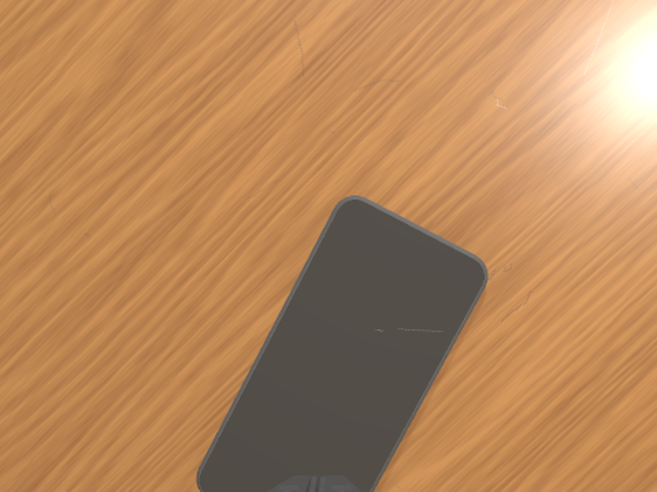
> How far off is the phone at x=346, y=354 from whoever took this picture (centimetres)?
about 24.7 centimetres
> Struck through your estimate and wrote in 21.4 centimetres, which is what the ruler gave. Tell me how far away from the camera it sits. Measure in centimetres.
21.4 centimetres
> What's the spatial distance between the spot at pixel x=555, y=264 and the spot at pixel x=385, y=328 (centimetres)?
about 7.2 centimetres
